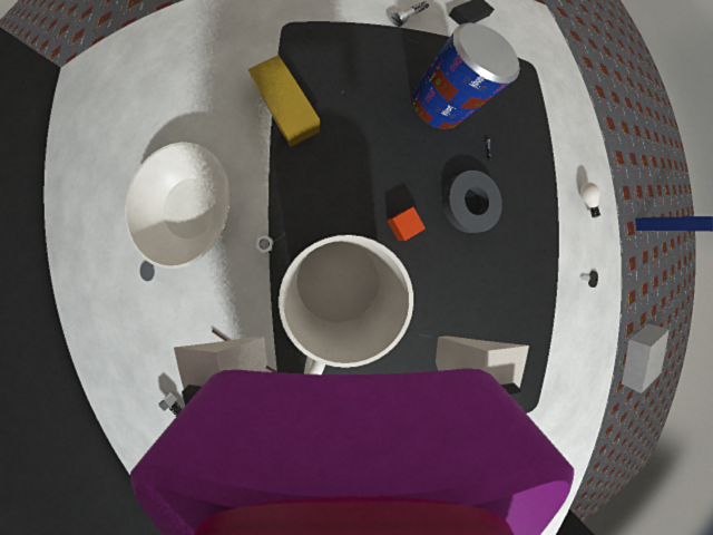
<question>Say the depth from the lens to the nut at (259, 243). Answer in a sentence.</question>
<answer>In camera coordinates, the nut at (259, 243) has a depth of 0.269m.</answer>
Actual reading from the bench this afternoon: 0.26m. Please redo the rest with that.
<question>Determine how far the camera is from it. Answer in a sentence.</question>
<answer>The nut at (259, 243) has a depth from the camera of 0.26m.</answer>
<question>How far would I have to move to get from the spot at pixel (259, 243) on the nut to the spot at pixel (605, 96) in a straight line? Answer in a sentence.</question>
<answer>Measured point to point, the spot at pixel (259, 243) on the nut and the spot at pixel (605, 96) are 2.63m apart.</answer>
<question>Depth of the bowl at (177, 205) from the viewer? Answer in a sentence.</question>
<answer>Along the camera's viewing axis, the bowl at (177, 205) is 0.25m out.</answer>
